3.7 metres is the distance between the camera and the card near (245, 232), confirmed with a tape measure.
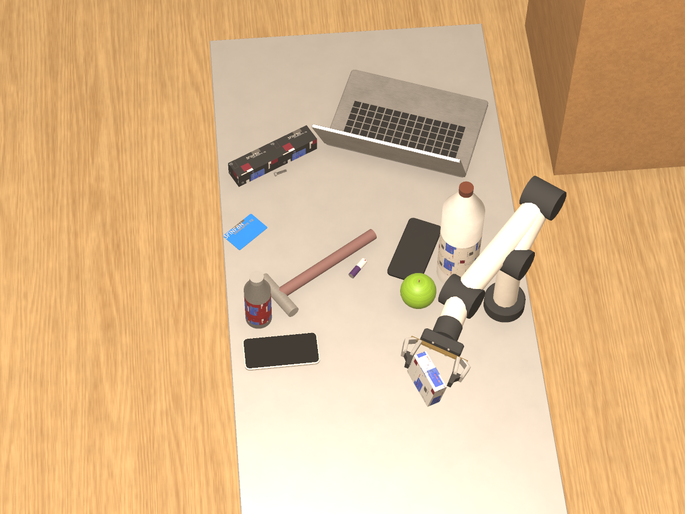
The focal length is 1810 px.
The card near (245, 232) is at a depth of 3.7 metres.
